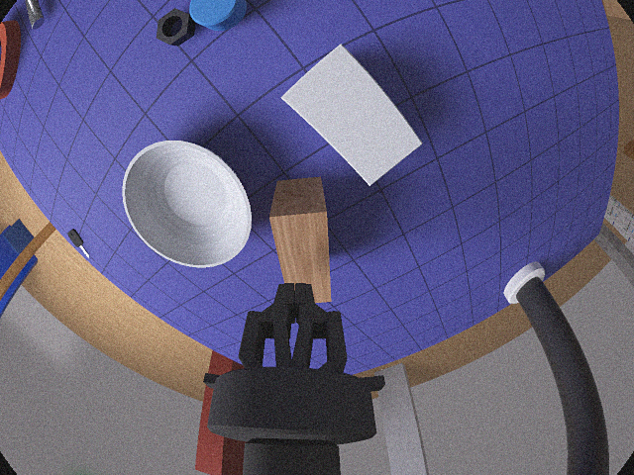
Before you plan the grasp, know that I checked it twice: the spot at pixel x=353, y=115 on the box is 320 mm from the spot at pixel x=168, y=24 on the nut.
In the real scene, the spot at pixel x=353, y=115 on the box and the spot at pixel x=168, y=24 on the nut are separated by 320 mm, point to point.
